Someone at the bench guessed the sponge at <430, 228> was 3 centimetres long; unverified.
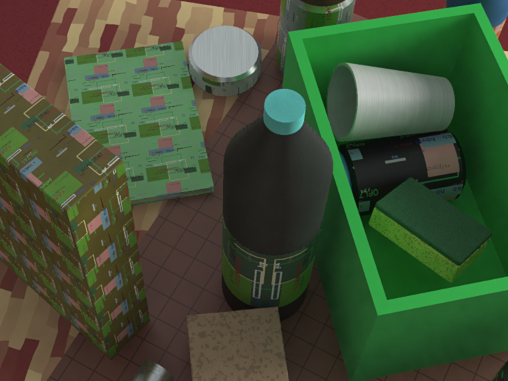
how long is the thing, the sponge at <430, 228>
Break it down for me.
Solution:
Depth ≈ 82.5 cm
Edges: (385, 196), (474, 259)
Span in pixels = √((474 - 385)² + (259 - 196)²) = 109 px
Focal length ≈ 870 px
Physical span = depth × span in pixels / focal length = 82.5 × 109 / 870 = 10.3 cm
